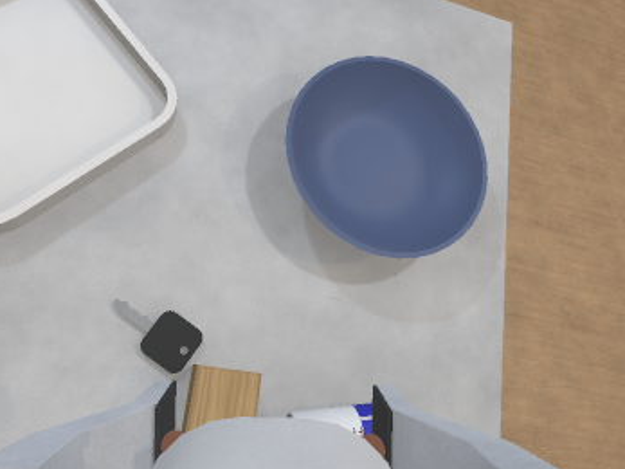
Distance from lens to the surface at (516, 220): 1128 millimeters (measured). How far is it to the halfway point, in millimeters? 564
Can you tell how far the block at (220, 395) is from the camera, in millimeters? 217
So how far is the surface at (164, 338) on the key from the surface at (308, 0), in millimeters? 231
